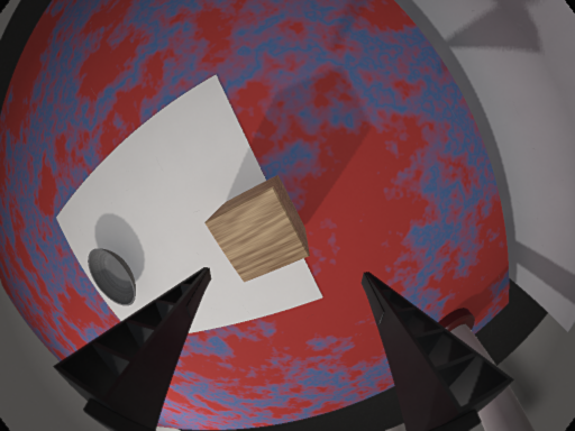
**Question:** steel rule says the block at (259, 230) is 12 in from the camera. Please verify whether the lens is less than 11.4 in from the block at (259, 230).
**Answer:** No.

